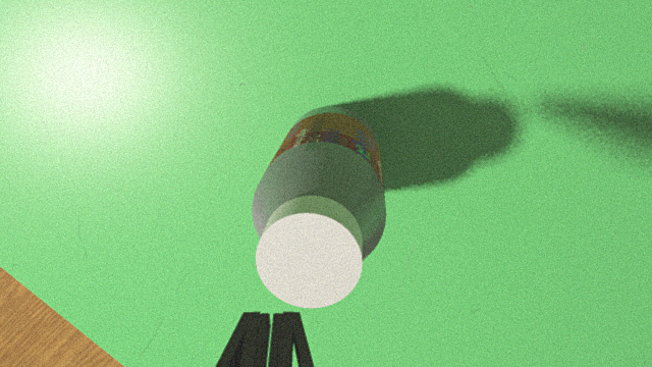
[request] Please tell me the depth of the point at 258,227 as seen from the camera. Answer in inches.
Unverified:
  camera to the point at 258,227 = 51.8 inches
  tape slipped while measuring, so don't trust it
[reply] roughly 6.4 inches
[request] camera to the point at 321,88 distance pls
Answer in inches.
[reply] roughly 9 inches
